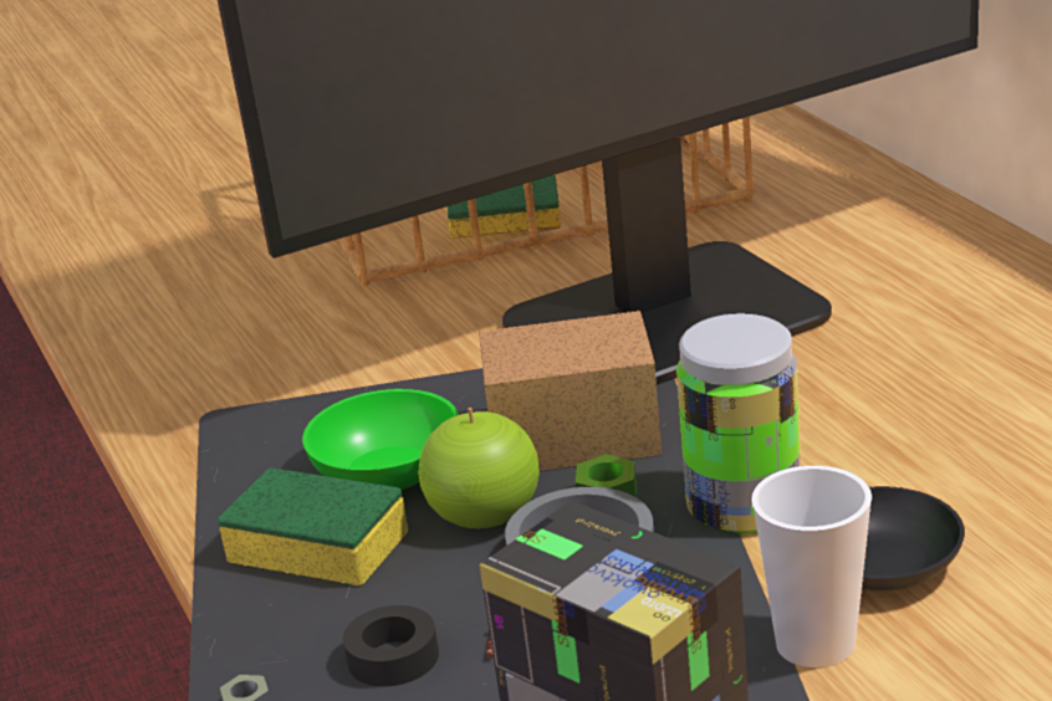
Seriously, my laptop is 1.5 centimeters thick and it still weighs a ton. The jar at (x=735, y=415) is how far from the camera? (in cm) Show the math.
True span ≈ 7.4 cm
Opposite edges: (681, 427), (799, 419)
Apparent span = √((799 − 681)² + (427 − 419)²) = 118 px
Focal length ≈ 1850 px
Depth = focal length × true span ÷ apparent span = 1850 × 7.4 ÷ 118 = 116.0 cm
